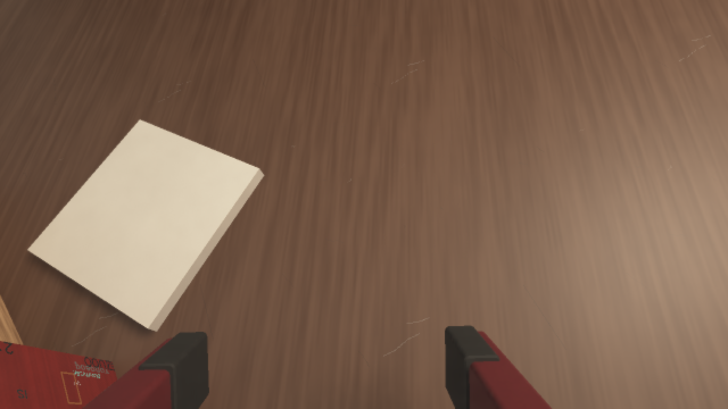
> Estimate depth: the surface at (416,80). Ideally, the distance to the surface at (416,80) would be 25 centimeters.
26.3 centimeters
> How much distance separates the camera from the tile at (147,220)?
23.8 centimeters
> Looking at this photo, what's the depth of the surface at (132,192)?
25 centimeters
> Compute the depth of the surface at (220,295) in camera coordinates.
21.8 centimeters
